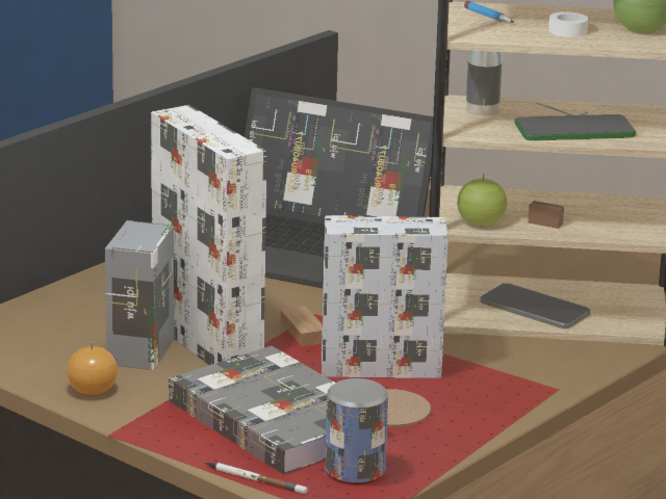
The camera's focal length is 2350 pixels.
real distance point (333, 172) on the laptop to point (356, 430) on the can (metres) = 0.8
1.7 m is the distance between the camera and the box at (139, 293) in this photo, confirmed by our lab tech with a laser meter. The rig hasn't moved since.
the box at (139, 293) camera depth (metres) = 1.7
